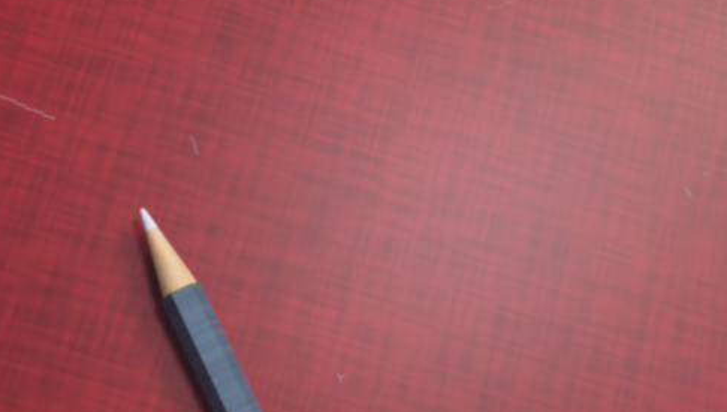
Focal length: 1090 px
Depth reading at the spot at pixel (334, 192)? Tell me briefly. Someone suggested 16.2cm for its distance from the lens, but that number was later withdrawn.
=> 22.6cm or so.
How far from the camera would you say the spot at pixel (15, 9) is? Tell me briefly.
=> The spot at pixel (15, 9) sits about 22.5cm away.
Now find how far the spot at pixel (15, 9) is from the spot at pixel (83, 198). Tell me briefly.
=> About 4.4cm apart.
